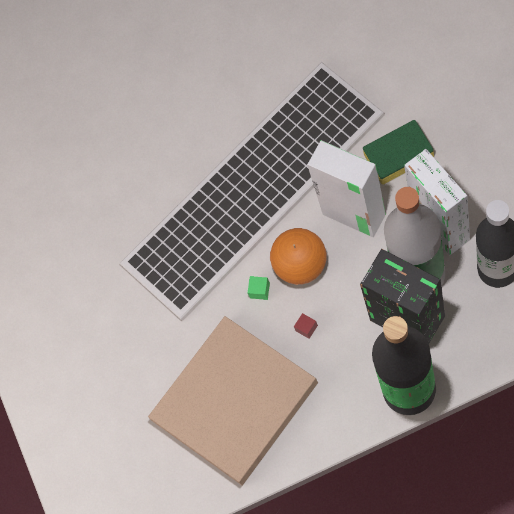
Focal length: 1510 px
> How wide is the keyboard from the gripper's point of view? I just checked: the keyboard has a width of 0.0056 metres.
That 0.0056 metres doesn't fit this picture. I'd estimate 0.13 metres.
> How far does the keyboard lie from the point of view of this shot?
2.24 metres
